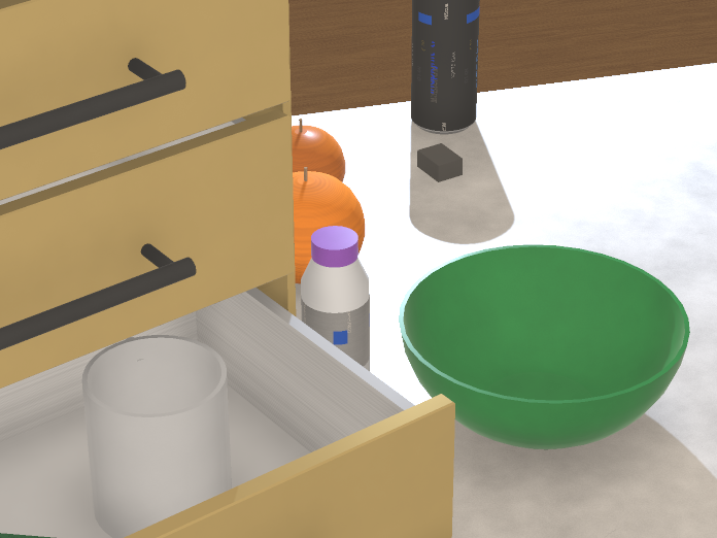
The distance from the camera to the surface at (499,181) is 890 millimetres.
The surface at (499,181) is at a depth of 890 millimetres.
